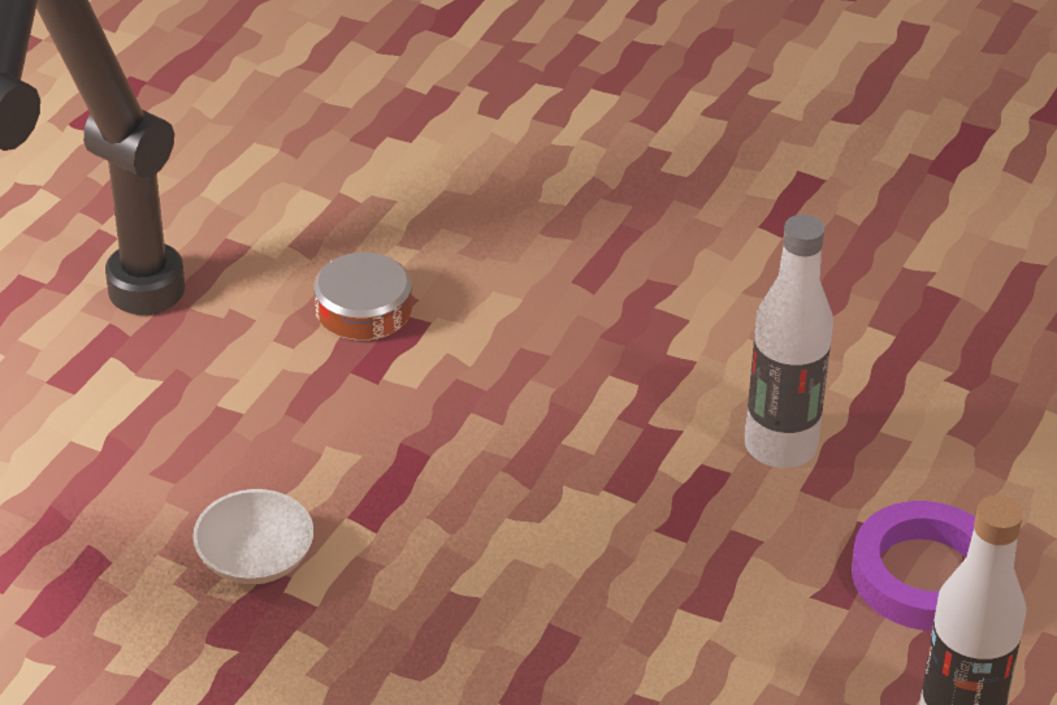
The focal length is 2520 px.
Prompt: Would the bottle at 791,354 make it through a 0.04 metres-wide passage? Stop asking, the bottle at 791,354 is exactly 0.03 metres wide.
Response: yes

